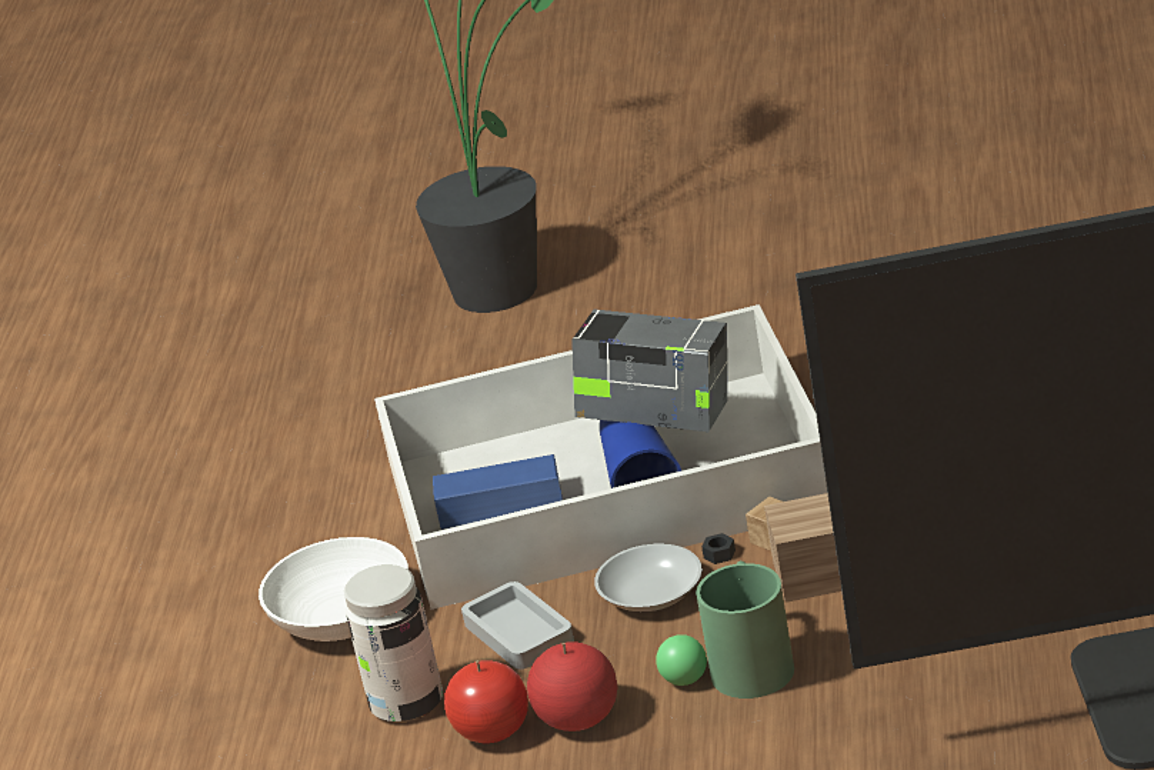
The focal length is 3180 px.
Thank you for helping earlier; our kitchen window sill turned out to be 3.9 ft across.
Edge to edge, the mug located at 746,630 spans 0.2 ft.
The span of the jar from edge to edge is 0.2 ft.
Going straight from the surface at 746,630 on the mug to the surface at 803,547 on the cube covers 0.5 ft.
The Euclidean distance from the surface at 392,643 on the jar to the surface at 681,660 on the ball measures 0.8 ft.
